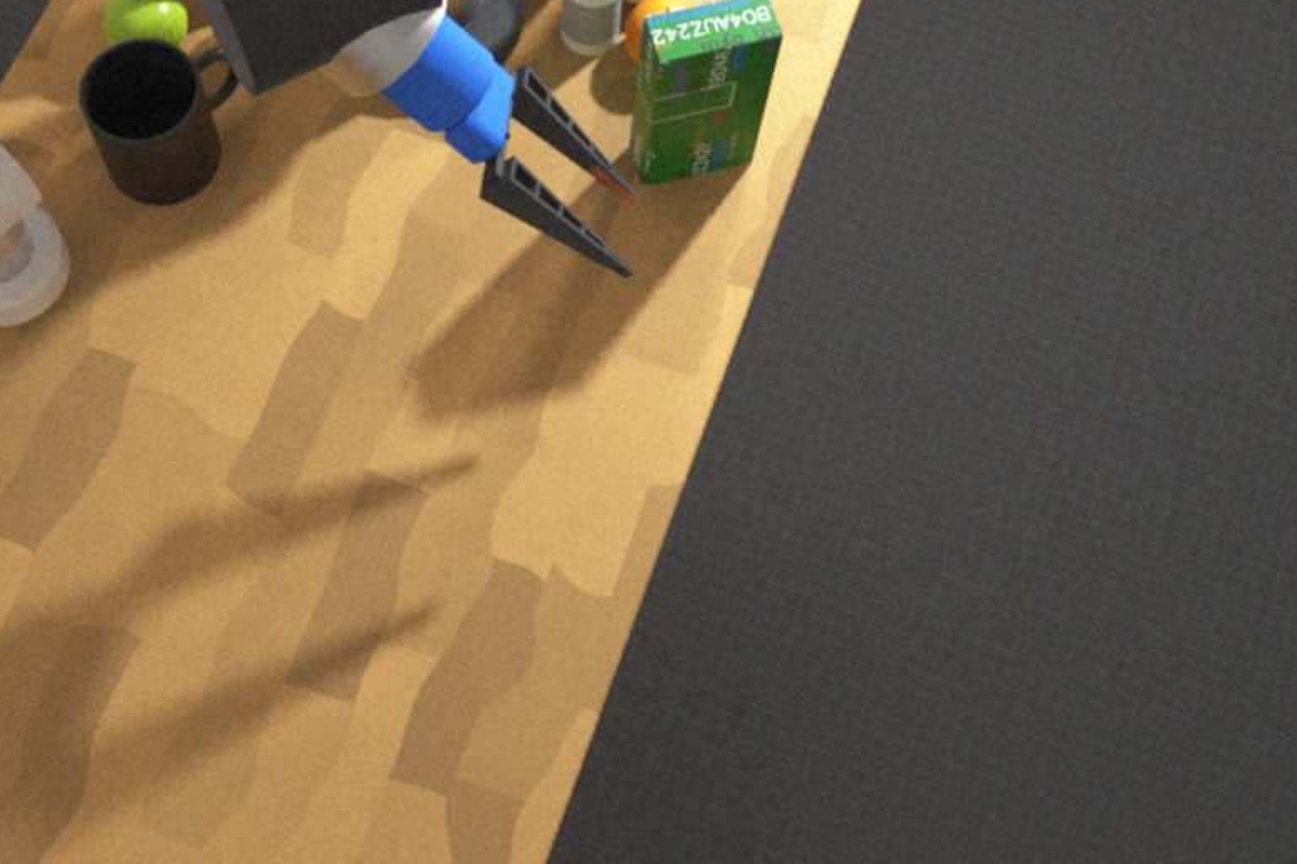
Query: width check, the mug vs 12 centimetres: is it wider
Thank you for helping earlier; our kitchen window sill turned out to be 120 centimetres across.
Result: no
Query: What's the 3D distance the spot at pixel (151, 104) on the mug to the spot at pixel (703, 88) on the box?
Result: 42 centimetres
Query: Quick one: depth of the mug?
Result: 135 centimetres
